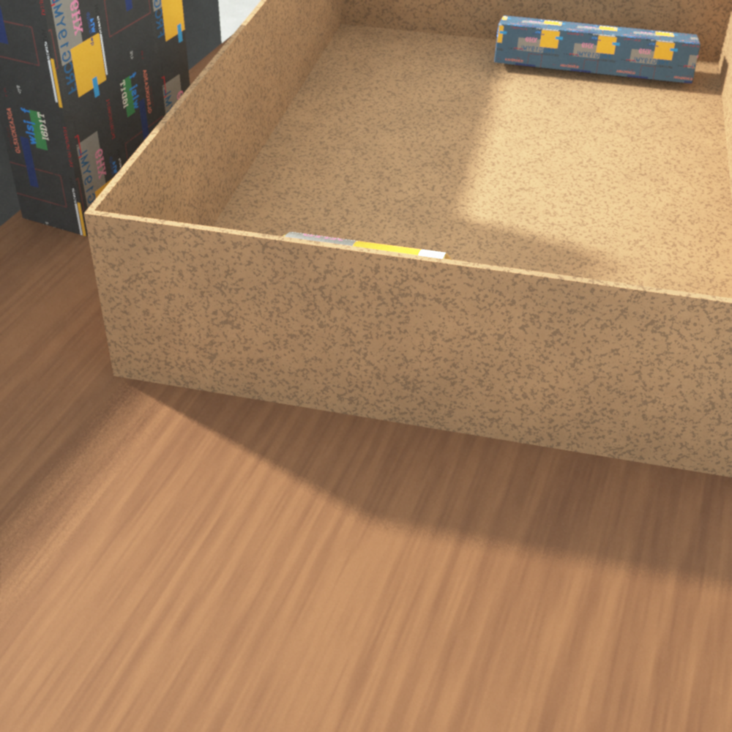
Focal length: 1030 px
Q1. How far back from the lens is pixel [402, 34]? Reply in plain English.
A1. I'd say 108.4 centimeters.

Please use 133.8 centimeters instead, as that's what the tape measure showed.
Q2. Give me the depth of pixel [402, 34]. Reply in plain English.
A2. That's 133.8 centimeters.

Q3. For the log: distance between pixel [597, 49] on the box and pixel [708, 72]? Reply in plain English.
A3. Straight line: 15.4 centimeters.

